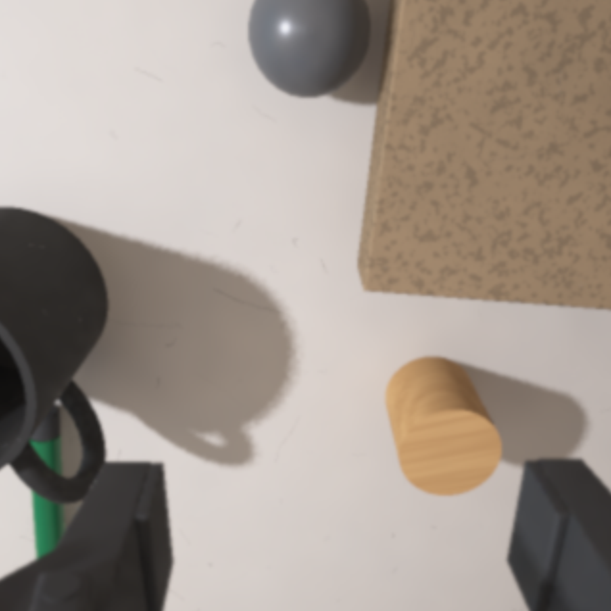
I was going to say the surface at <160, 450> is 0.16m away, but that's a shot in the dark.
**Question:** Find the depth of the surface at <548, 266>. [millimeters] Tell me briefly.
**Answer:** Close to 239 mm.

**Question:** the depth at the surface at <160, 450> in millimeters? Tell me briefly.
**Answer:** 304 mm or so.

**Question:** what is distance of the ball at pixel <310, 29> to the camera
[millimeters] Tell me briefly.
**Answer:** 208 mm from the camera.

